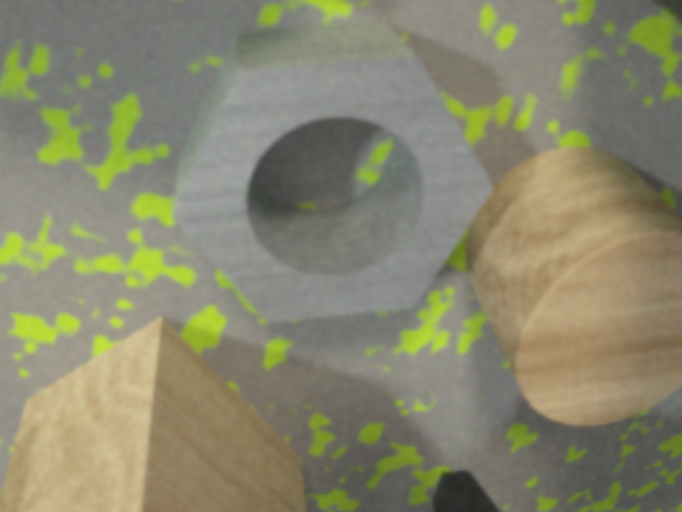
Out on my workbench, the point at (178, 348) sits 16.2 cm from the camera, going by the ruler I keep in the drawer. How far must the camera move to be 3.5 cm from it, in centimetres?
12.7 cm
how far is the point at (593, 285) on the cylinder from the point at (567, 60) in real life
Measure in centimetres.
~5 cm
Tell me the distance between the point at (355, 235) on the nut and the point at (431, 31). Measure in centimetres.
~4.4 cm
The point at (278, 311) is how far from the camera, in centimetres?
~13.4 cm
